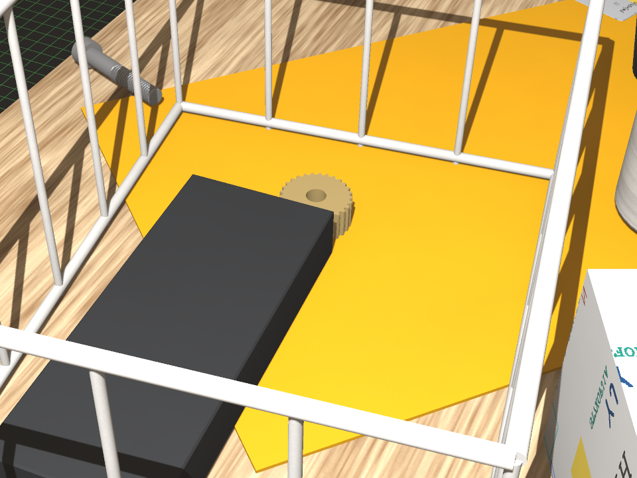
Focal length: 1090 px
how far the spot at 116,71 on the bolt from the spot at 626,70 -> Approx. 291 mm.
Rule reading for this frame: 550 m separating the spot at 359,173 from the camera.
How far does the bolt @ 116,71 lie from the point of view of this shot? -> Approx. 598 mm.
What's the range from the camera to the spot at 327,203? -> Approx. 512 mm.
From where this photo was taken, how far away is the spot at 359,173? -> Roughly 553 mm. The 550 m figure must have the wrong number or unit.
